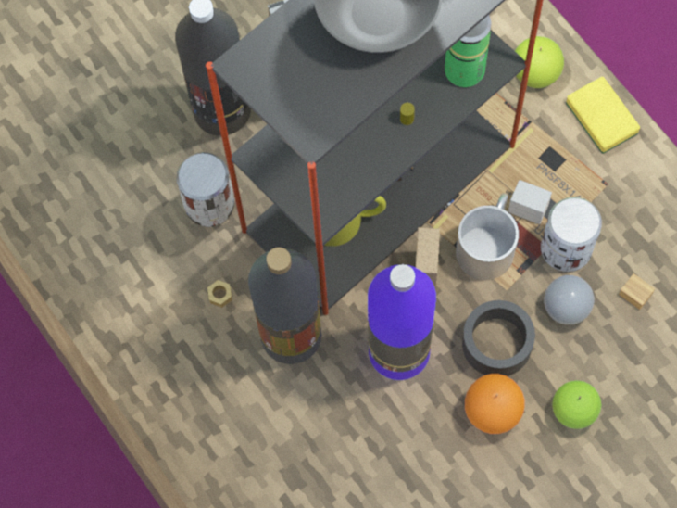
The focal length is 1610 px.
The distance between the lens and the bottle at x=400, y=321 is 204 cm.
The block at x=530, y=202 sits 231 cm from the camera.
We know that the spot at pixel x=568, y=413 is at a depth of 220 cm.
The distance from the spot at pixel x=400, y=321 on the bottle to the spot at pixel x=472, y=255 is 25 cm.
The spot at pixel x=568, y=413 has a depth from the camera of 220 cm.
